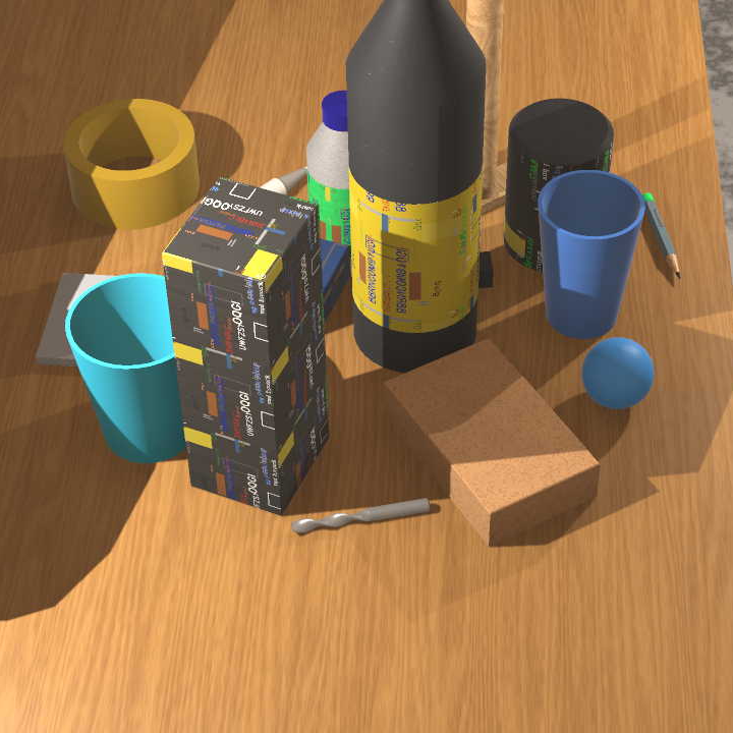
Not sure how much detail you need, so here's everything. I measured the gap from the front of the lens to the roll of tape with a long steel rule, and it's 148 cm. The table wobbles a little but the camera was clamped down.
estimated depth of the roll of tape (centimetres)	148
